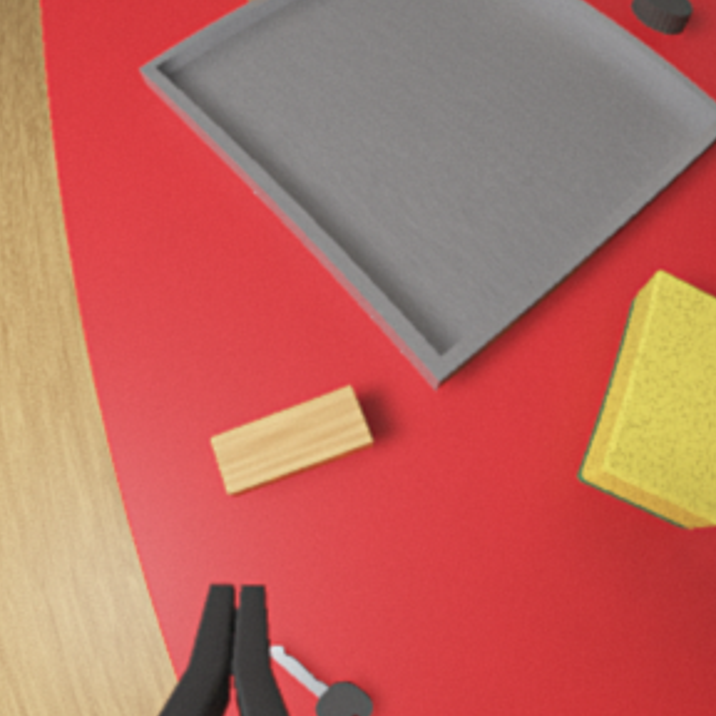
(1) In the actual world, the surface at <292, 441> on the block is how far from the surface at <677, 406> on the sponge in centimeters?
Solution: 16.3 centimetres or so.
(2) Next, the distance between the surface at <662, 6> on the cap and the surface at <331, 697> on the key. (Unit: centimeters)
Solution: Straight line: 45.6 centimetres.
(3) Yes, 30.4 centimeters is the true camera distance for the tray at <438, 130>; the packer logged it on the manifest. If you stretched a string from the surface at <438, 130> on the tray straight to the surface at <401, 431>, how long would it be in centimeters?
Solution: Straight line: 16.8 centimetres.
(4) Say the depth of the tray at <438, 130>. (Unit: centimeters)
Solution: Based on your figure, 30.4 centimetres.
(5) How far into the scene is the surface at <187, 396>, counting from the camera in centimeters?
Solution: The camera is 26.4 centimetres from the surface at <187, 396>.
